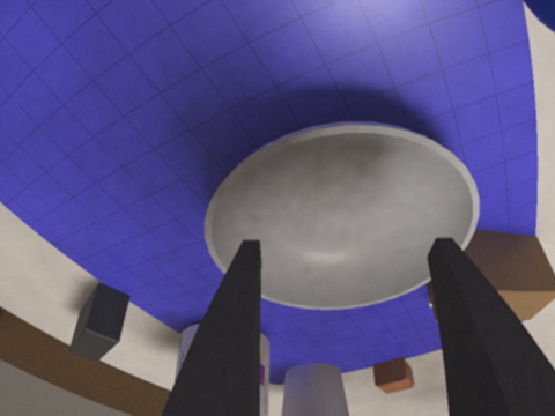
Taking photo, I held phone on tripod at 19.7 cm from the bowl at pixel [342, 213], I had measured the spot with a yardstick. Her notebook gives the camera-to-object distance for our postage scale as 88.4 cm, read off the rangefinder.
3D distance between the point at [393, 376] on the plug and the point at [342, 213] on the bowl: 24.8 cm
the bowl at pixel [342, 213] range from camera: 19.7 cm
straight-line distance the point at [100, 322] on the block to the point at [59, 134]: 14.2 cm
